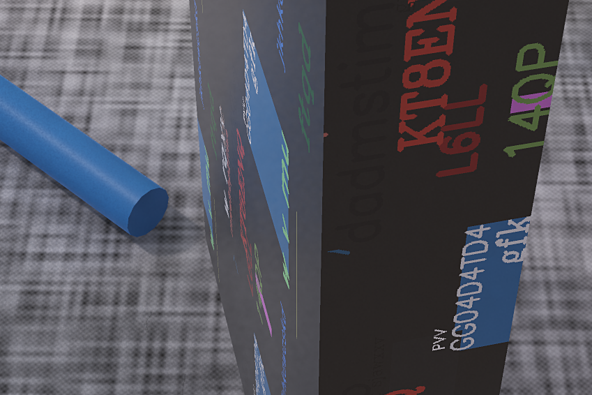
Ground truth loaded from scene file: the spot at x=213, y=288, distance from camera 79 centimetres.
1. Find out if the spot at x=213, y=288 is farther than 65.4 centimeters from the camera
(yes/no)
Yes
